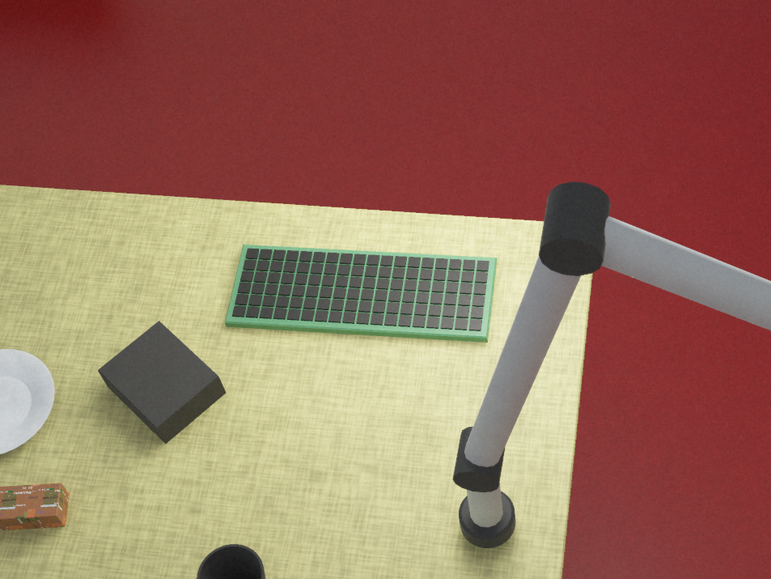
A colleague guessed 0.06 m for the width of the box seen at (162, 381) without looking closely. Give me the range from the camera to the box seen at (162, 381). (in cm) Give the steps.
True size ≈ 13.4 cm
Edges: (127, 346), (198, 416)
Apparent size = √((198 - 127)² + (416 - 346)²) = 100 px
Focal length ≈ 1330 px
Depth = focal length × true size / apparent size = 1330 × 13.4 / 100 = 178.2 cm
